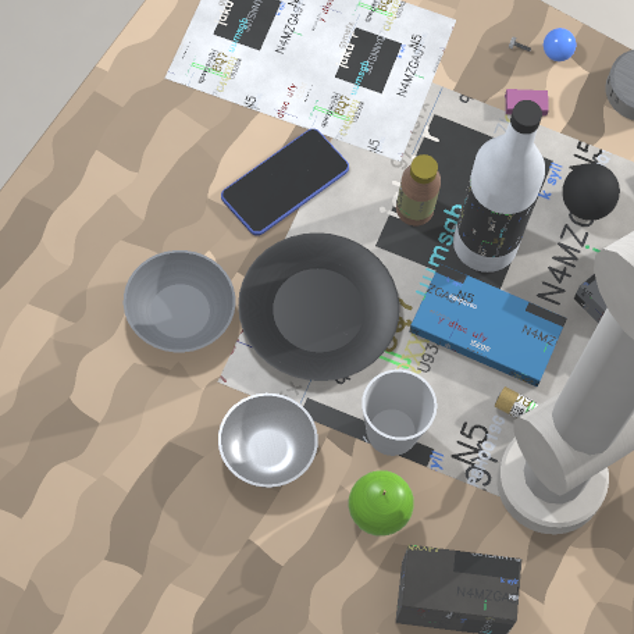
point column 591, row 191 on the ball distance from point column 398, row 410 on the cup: 0.34 metres
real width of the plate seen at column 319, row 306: 0.18 metres
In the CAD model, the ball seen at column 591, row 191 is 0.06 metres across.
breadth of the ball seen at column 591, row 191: 0.06 metres
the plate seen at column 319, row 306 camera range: 1.9 metres
